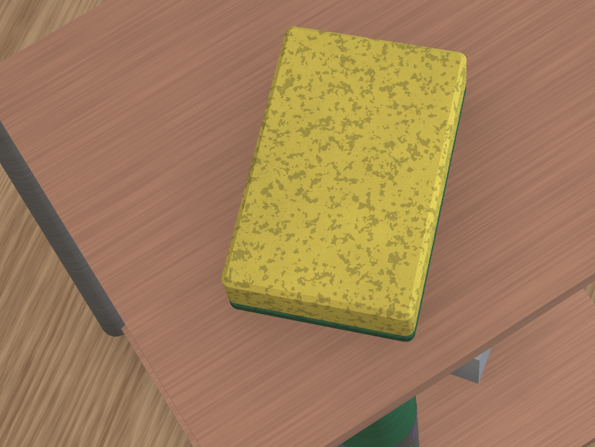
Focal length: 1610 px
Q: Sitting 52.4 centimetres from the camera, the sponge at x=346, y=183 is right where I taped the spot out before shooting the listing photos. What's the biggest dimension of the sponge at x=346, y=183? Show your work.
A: Distance = 52.4 cm, as given
Opposite edges: (314, 323), (373, 39)
Size in the image = √((373 - 314)² + (323 - 39)²) = 290 px
Real size = distance · size in the image / focal length = 52.4 · 290 / 1610 = 9.4 cm
